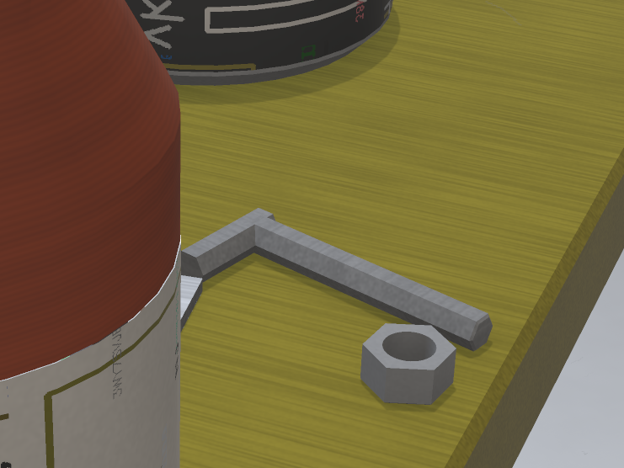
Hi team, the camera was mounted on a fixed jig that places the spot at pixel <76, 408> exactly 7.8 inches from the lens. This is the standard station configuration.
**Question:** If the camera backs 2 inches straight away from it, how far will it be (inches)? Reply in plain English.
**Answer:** It works out to 9.8 inches.

